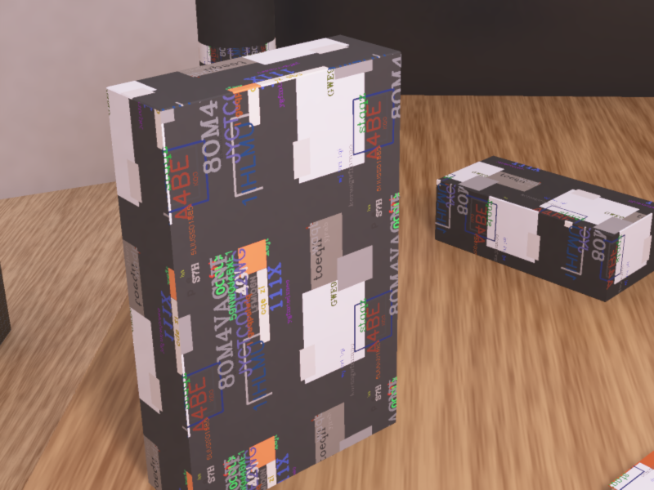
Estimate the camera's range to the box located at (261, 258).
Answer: 65.6 cm.
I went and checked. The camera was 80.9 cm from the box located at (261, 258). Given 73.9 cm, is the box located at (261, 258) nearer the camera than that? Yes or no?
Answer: No.
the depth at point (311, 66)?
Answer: 79.8 cm.
